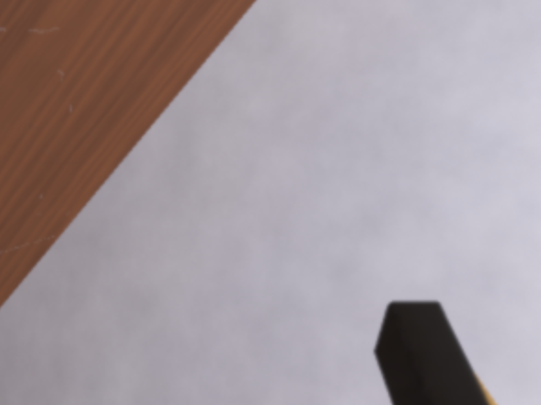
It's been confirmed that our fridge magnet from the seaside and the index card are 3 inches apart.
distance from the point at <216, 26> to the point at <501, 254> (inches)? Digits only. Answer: 12.6
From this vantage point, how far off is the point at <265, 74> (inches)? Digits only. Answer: 23.7
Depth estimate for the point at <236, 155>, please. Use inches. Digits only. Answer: 23.8
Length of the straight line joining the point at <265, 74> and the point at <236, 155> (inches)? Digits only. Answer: 3.3
